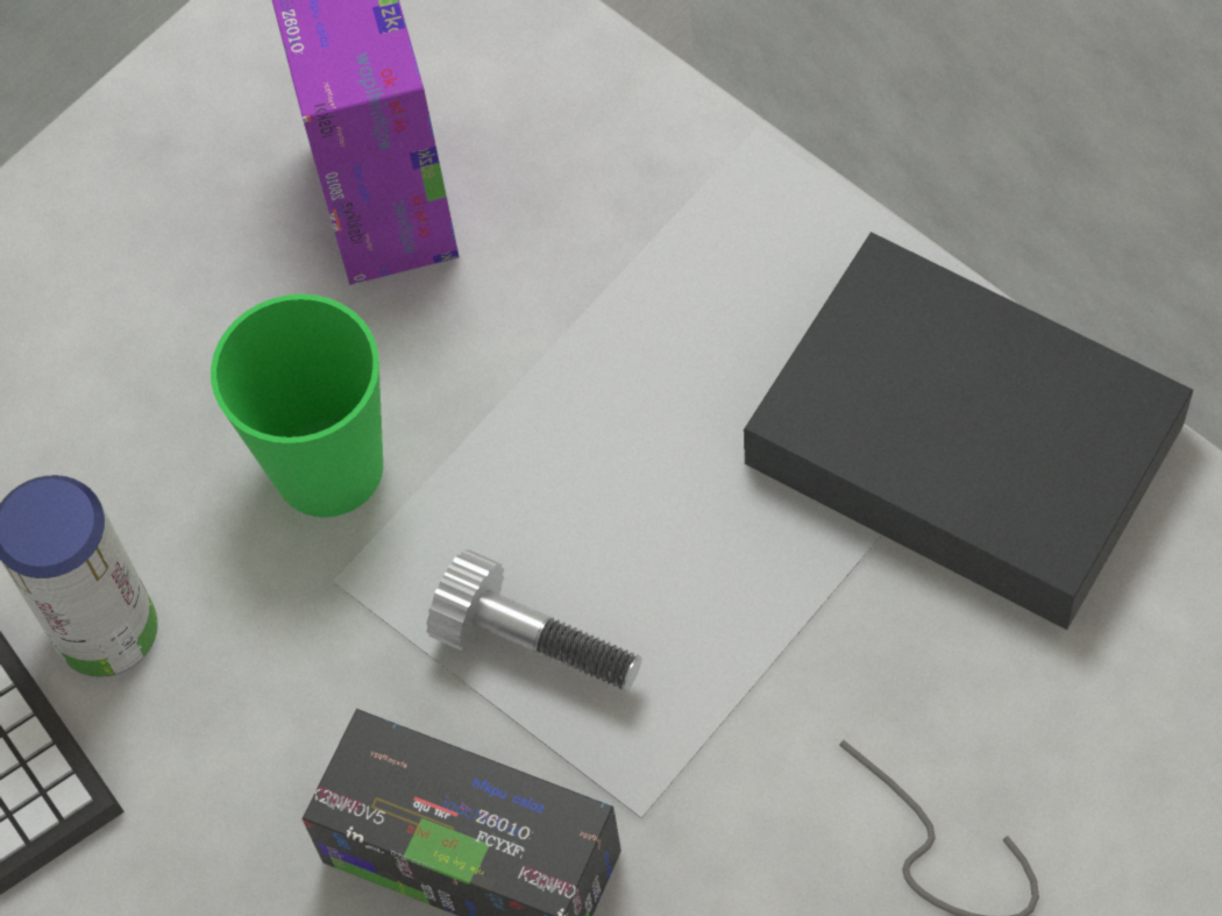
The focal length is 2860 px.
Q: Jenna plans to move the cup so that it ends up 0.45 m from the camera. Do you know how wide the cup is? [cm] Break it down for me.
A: Depth ~ 140.6 cm
Edges: (248, 446), (378, 356)
Apparent size = sqrt((378 - 248)**2 + (446 - 356)**2) = 158 px
Physical size = depth * apparent size / focal length = 140.6 * 158 / 2860 = 7.8 cm
